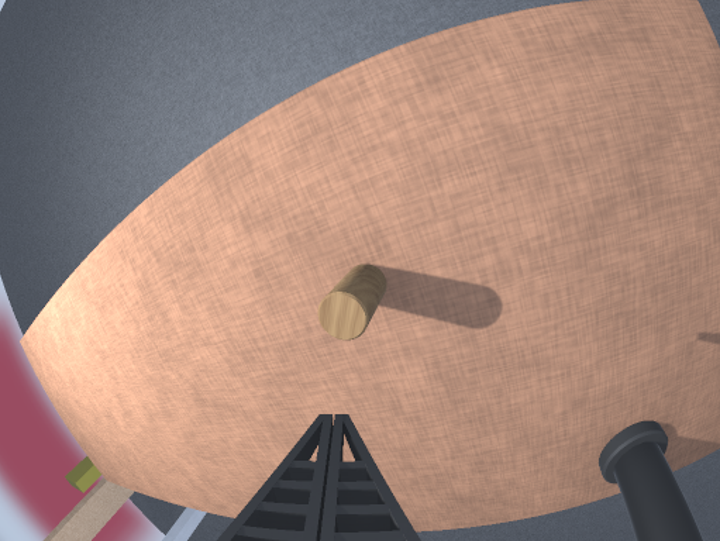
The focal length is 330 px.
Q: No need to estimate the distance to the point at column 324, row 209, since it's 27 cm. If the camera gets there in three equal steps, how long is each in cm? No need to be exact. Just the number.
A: 9
